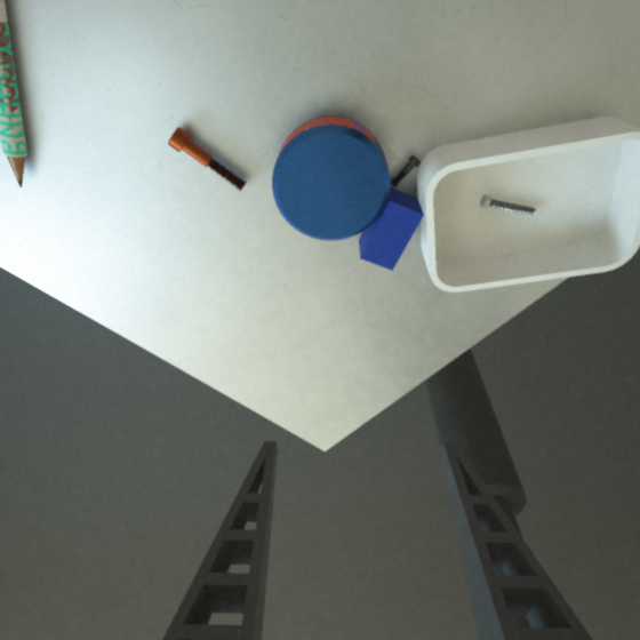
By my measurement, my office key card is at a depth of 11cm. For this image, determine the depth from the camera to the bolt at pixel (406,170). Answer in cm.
34cm

